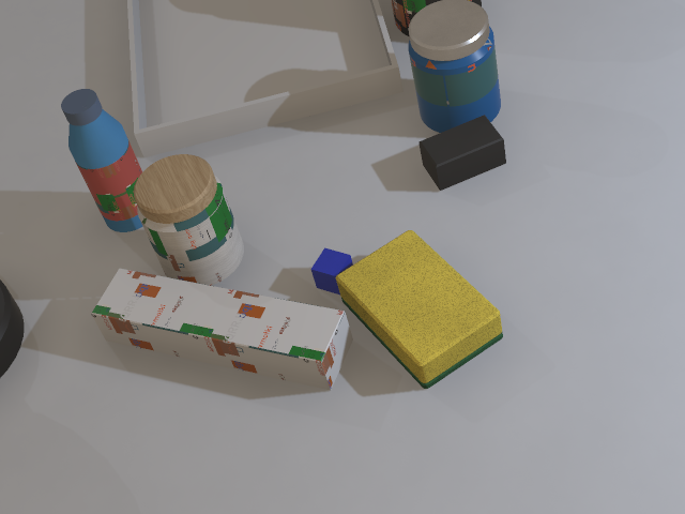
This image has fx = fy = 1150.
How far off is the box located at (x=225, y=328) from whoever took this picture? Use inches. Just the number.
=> 33.8
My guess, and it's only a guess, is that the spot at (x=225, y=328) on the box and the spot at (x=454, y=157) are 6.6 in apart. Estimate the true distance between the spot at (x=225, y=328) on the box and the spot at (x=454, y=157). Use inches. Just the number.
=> 9.4
